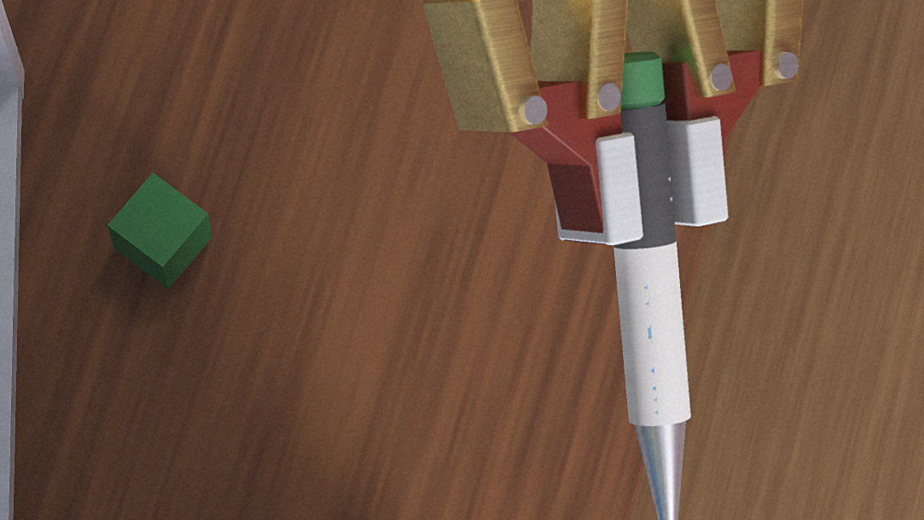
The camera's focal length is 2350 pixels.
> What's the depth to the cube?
Roughly 27 inches
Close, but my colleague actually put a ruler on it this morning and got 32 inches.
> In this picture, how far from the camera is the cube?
32 inches
